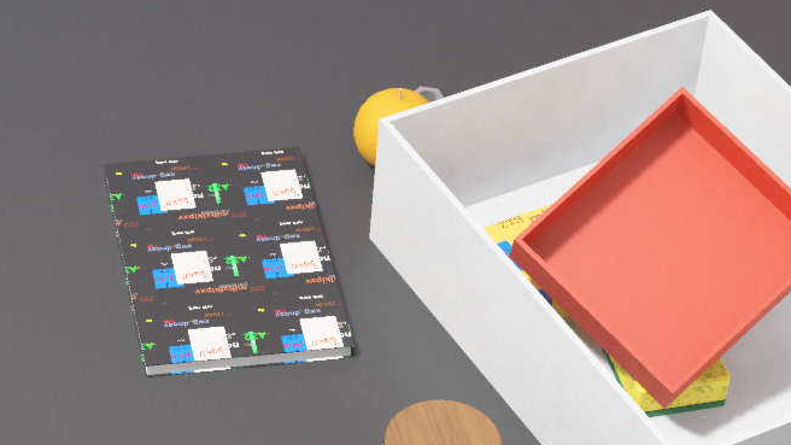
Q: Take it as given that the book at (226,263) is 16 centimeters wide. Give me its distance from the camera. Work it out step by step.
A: True span = 16.0 cm (from the question)
Edge pixels: (124, 271), (327, 251)
Span in the image = √((327 − 124)² + (271 − 251)²) = 204 px
Focal length ≈ 2980 px
Depth = focal length × true span ÷ span in the image = 2980 × 16.0 ÷ 204 = 233.7 cm
